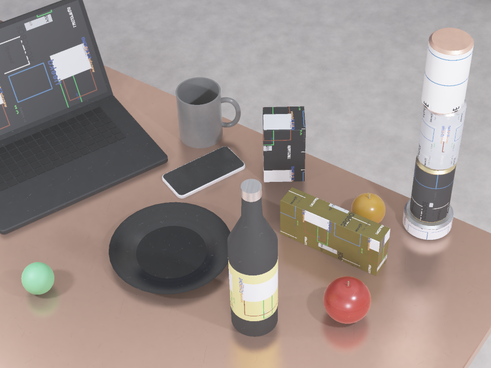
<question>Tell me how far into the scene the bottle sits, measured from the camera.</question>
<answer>1.53 m</answer>
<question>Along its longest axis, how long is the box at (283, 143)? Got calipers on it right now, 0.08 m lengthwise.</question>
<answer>0.08 m</answer>
